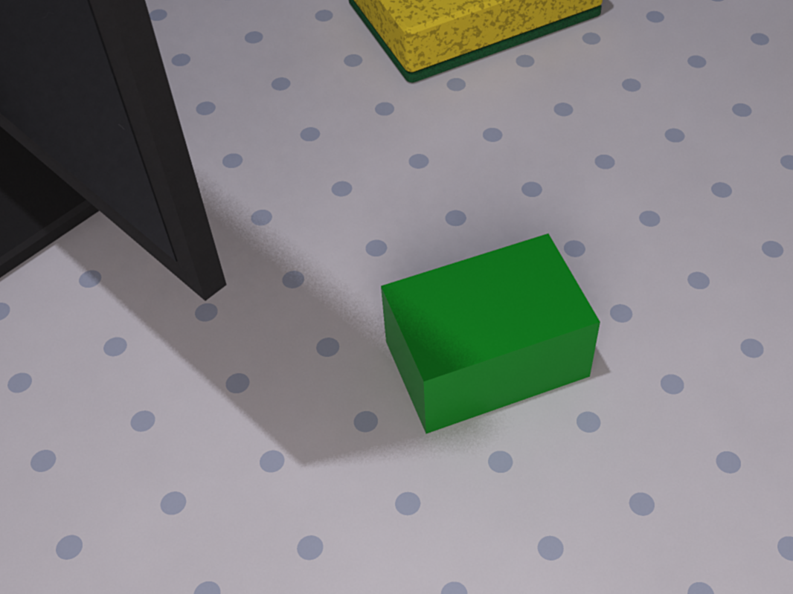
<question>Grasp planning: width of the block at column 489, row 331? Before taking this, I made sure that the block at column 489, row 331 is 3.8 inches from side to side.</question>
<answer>3.8 inches</answer>
